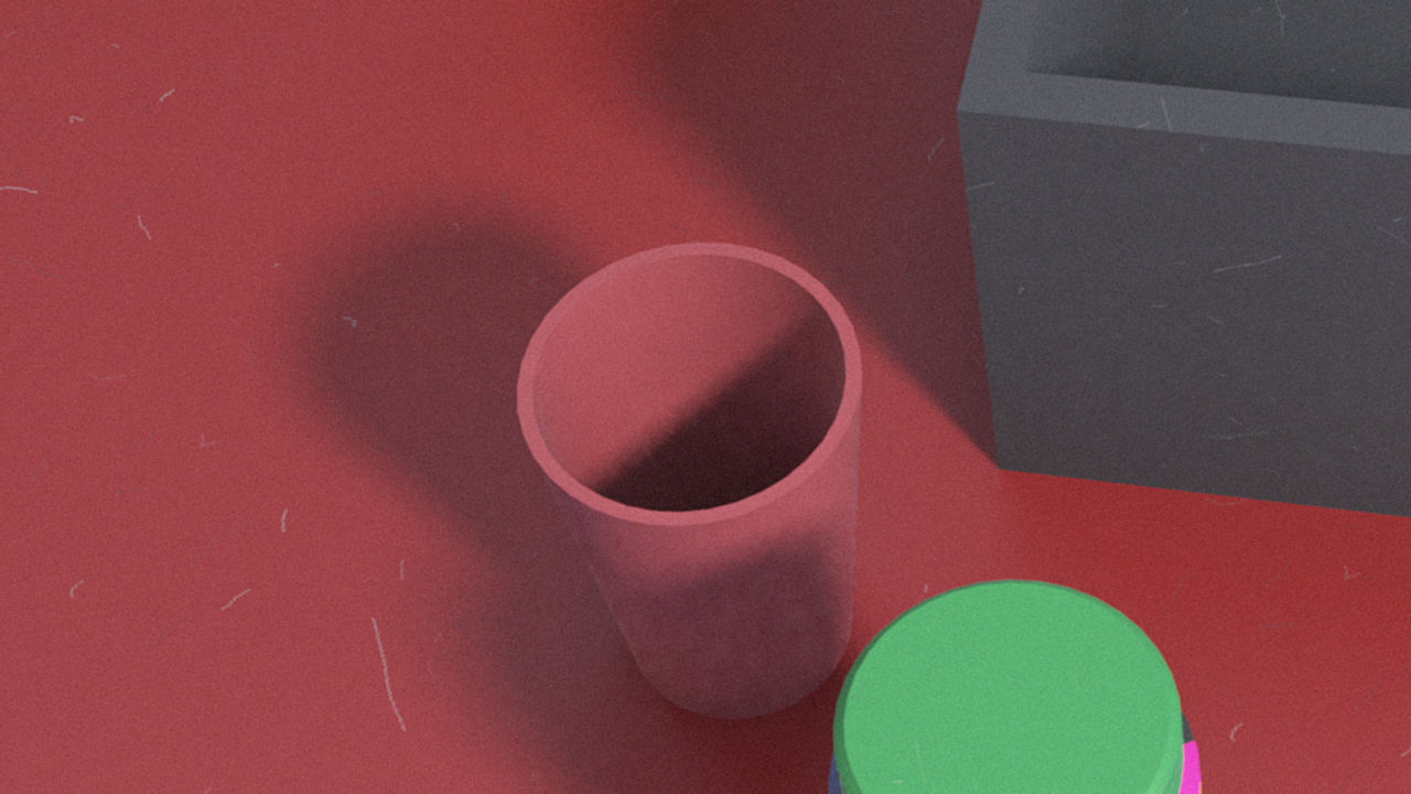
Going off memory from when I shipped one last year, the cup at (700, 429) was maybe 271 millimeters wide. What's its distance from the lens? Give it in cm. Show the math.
Physical size ≈ 6.2 cm
Endpoints: (579, 545), (860, 404)
Size in the image = sqrt((860 - 579)^2 + (545 - 404)^2) = 314 px
Focal length ≈ 4250 px
Distance = focal length * physical size / size in the image = 4250 * 6.2 / 314 = 83.9 cm
